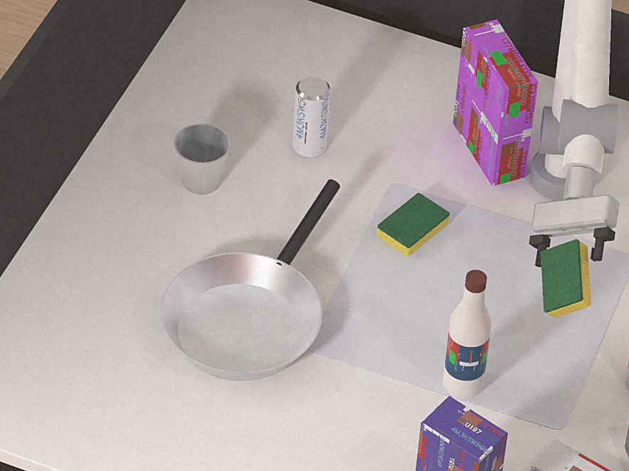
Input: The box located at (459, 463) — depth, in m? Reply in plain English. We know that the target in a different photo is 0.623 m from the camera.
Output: Depth: 4.16 m.
